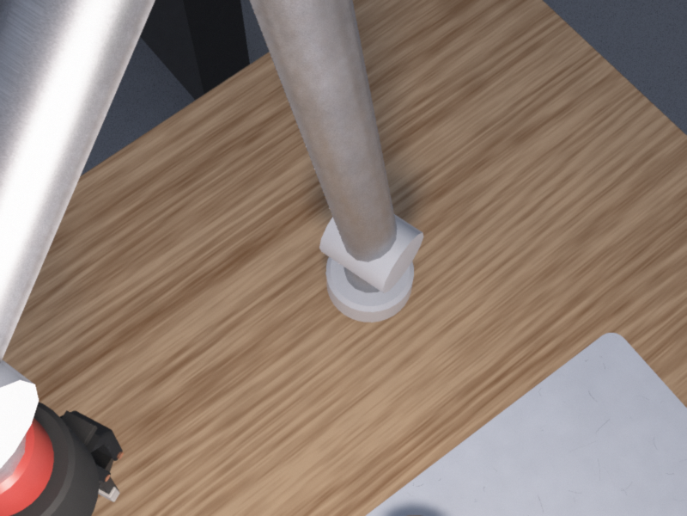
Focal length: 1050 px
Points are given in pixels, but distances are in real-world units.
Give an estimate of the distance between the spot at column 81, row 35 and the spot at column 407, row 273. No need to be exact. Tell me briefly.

Roughly 65 cm in a straight line.

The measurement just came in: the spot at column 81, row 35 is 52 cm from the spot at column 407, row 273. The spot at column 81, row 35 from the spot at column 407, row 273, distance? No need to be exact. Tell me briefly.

From what you told me, 52 cm.

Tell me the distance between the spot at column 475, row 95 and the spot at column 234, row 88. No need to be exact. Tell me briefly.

I get 20 cm.

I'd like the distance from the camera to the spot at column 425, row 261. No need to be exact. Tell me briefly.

It's 80 cm away.

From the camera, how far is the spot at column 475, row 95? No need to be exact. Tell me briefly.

86 cm.

